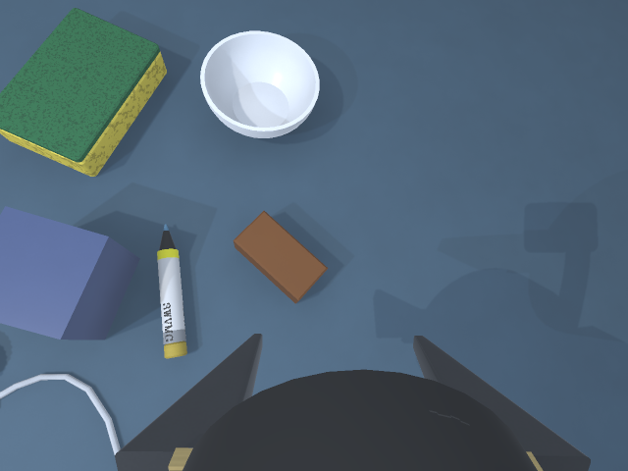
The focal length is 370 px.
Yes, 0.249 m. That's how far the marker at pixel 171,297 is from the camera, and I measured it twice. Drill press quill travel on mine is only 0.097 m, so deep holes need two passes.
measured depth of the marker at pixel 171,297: 0.249 m
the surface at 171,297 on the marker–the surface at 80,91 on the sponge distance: 0.162 m
